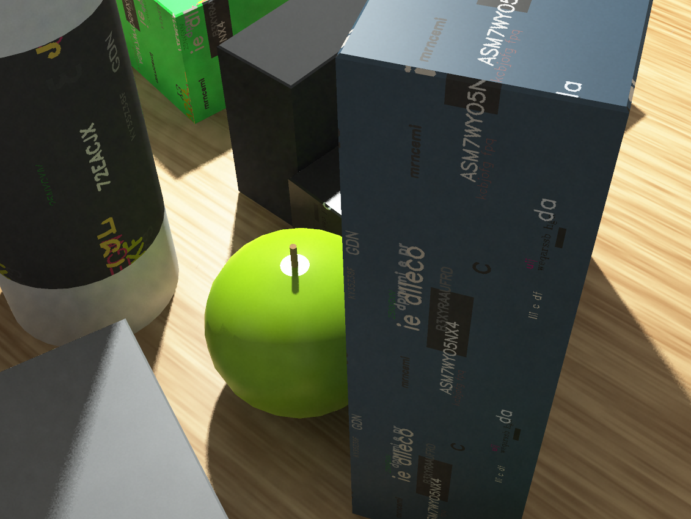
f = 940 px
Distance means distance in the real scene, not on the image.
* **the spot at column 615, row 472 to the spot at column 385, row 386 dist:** 13 cm
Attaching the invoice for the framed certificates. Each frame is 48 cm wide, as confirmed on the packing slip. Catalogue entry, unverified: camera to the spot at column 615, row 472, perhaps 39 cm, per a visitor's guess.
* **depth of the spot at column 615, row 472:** 36 cm
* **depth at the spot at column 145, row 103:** 51 cm
